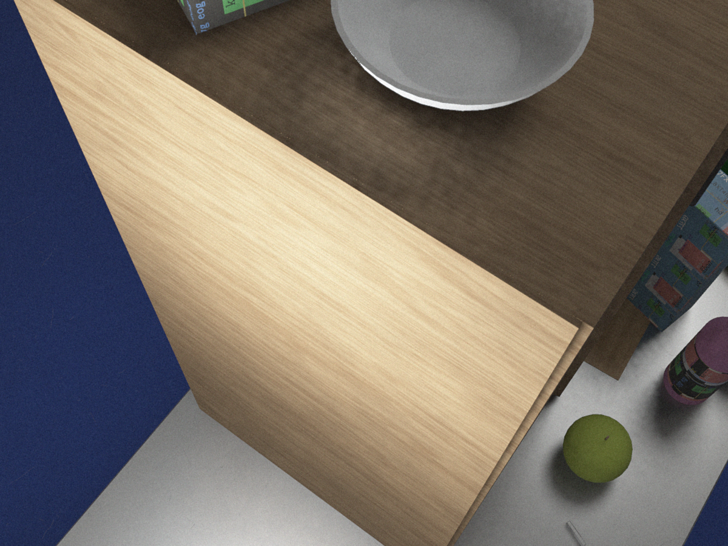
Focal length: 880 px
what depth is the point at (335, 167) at 0.385 meters
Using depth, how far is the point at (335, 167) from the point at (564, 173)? 0.101 meters
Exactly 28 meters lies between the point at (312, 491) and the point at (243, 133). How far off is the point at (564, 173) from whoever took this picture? 0.387 meters
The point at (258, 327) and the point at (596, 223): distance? 0.32 meters
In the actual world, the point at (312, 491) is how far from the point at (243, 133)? It looks closer to 0.679 meters, so I'd double-check that 28 meters.
